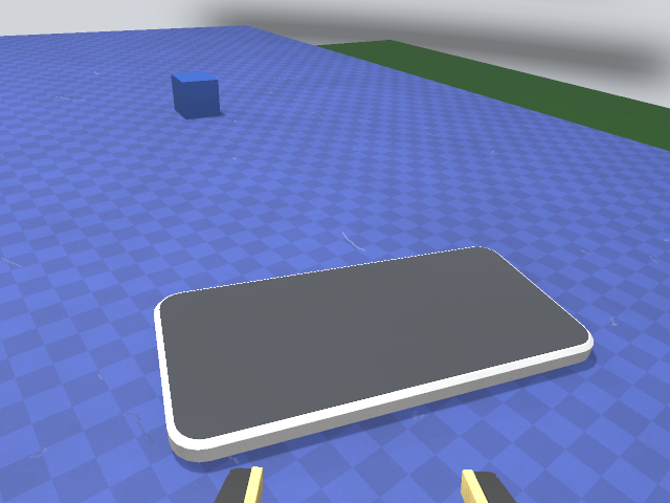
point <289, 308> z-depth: 7.1in
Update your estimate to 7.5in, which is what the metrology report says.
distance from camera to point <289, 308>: 7.5in
